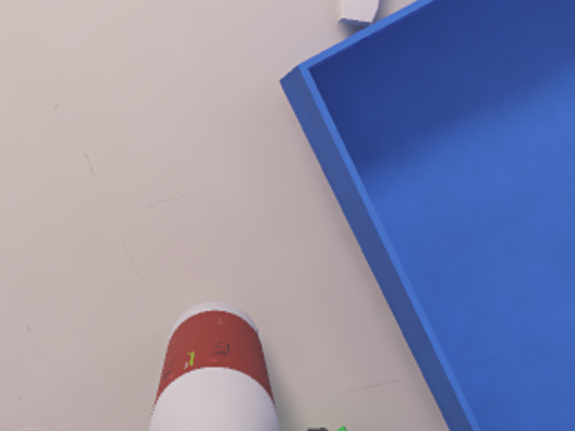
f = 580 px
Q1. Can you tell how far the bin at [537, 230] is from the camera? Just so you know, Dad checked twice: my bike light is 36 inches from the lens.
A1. The bin at [537, 230] sits about 11.8 inches away.

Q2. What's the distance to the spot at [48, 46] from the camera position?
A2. Somewhere near 10.3 inches.

